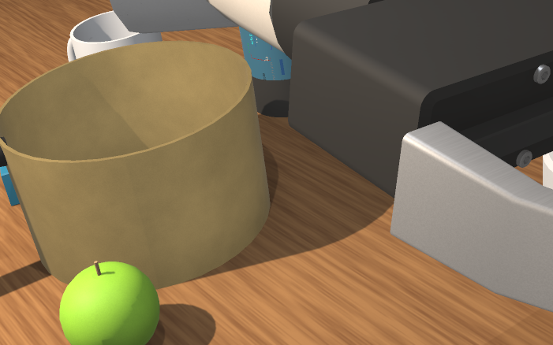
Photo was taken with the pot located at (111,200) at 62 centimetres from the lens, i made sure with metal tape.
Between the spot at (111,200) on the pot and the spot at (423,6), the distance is 40 centimetres.
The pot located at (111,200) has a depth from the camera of 62 centimetres.
